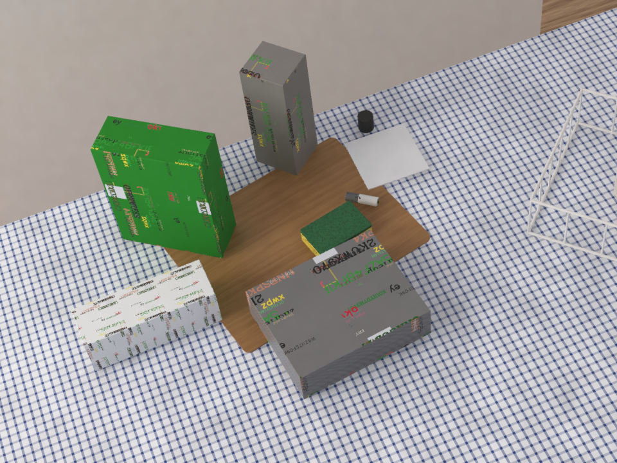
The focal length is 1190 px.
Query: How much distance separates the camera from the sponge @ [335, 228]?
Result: 1.75 m
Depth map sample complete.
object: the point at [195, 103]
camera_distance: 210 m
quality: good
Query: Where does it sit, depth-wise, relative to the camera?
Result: About 2.3 m, going by the photo. Is 210 m a typo?
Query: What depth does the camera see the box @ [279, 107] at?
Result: 1.73 m
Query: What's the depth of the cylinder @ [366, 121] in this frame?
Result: 1.87 m
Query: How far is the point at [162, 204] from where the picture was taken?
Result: 1.69 m
